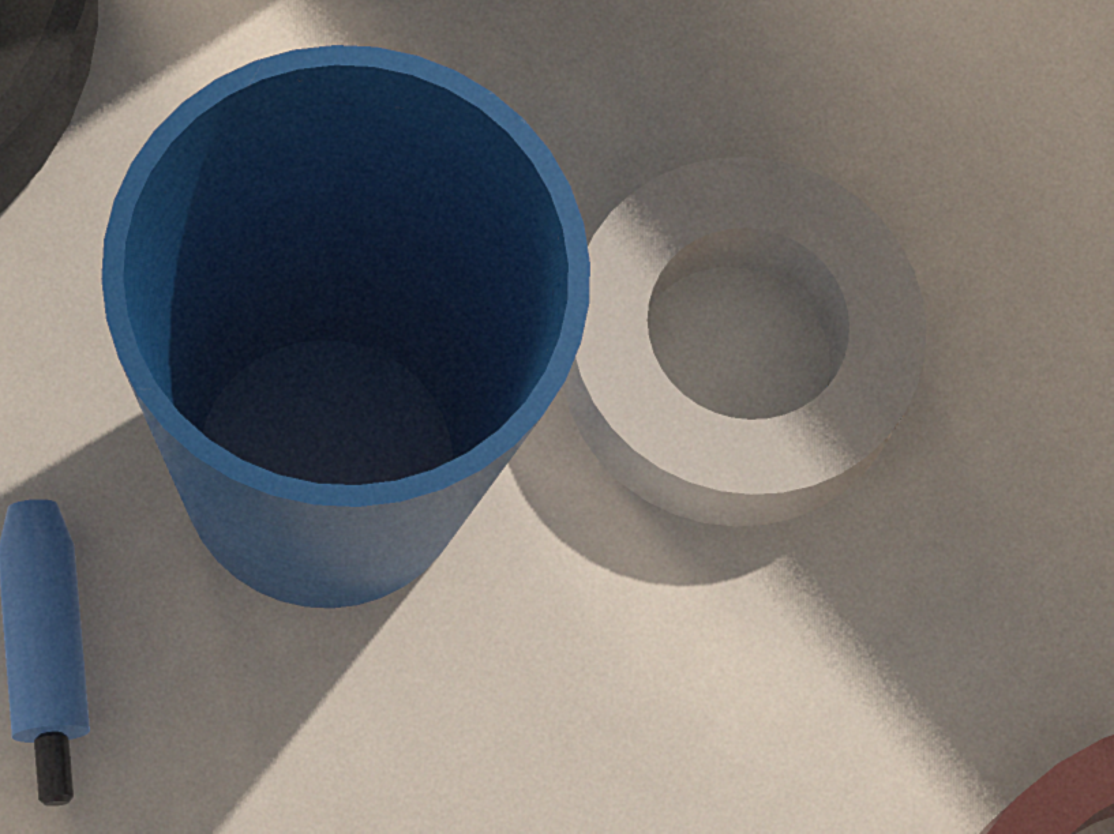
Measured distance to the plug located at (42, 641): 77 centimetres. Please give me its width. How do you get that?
Depth ≈ 77.0 cm (given)
Edge pixels: (5, 655), (83, 649)
Size in the image = √((83 − 5)² + (655 − 649)²) = 78 px
Focal length ≈ 3670 px
Physical size = depth × size in the image ÷ focal length = 77.0 × 78 ÷ 3670 = 1.6 cm
